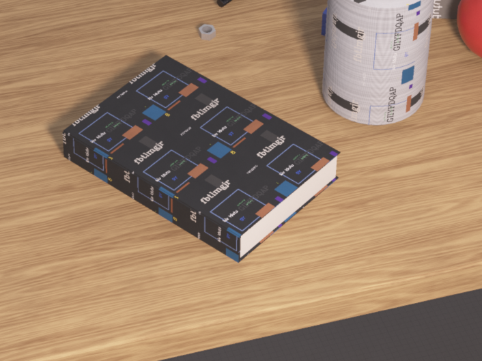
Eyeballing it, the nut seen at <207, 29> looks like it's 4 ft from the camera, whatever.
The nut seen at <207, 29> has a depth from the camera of 6 ft.
